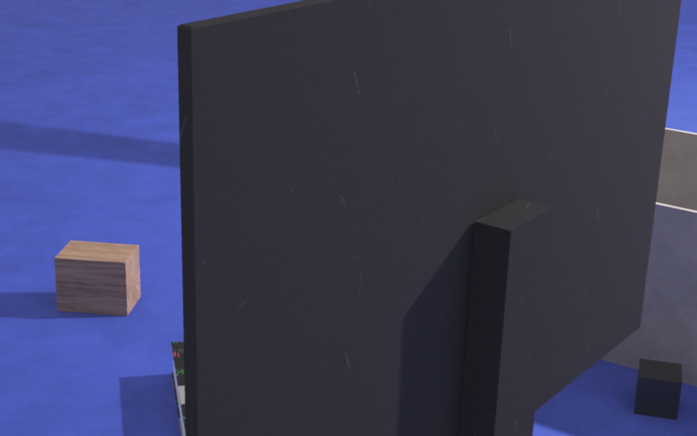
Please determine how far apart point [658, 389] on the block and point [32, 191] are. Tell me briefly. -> About 895 mm.
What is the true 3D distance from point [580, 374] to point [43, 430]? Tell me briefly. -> Roughly 454 mm in a straight line.
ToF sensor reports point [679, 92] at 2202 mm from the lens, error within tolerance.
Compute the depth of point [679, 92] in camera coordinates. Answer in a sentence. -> That's 2202 mm.
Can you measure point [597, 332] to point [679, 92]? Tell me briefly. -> 1376 mm
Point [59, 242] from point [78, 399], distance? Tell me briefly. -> Straight line: 391 mm.
